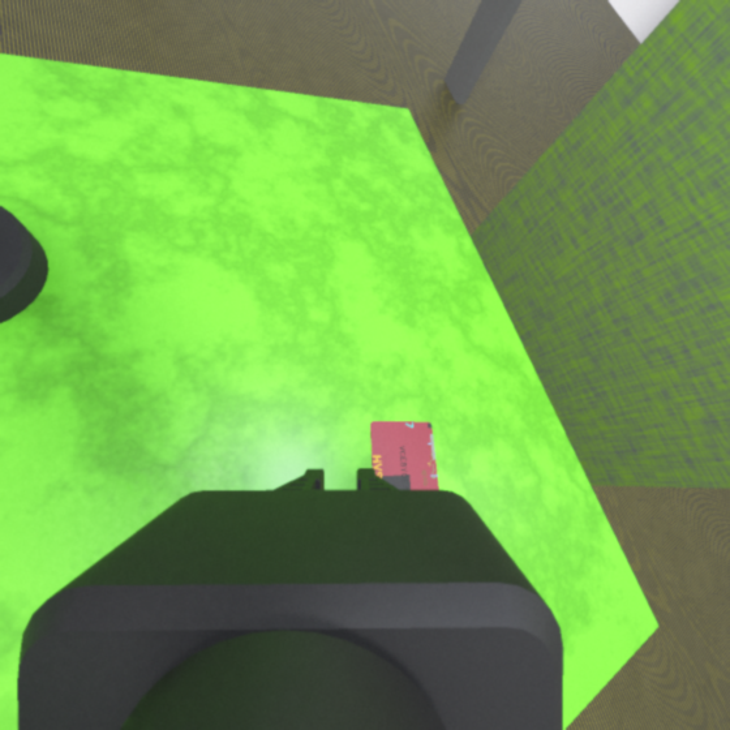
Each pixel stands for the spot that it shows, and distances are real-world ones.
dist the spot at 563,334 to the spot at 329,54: 168.9 cm
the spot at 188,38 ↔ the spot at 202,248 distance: 157.2 cm
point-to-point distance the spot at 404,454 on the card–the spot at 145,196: 28.5 cm
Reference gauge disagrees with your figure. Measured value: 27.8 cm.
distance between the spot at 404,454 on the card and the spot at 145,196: 27.8 cm
